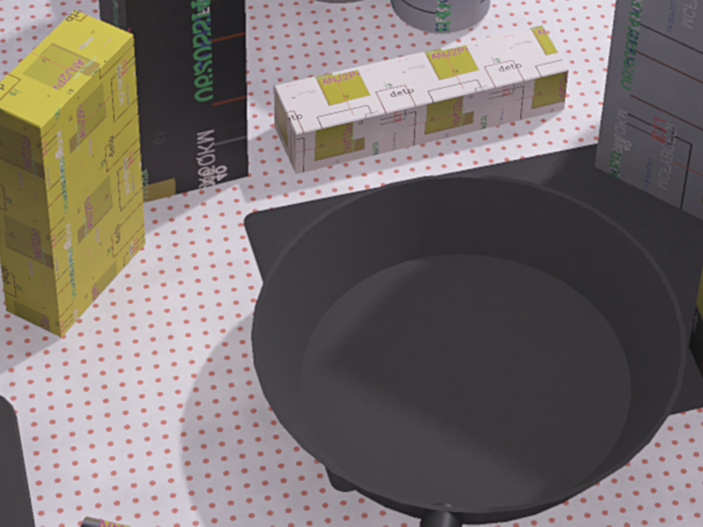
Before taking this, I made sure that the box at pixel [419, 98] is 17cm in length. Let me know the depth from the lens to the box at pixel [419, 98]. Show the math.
Real span ≈ 17.0 cm (given)
Edge pixels: (277, 132), (563, 63)
Apparent span = √((563 − 277)² + (132 − 63)²) = 294 px
Focal length ≈ 2420 px
Depth = focal length × real span / apparent span = 2420 × 17.0 / 294 = 139.9 cm
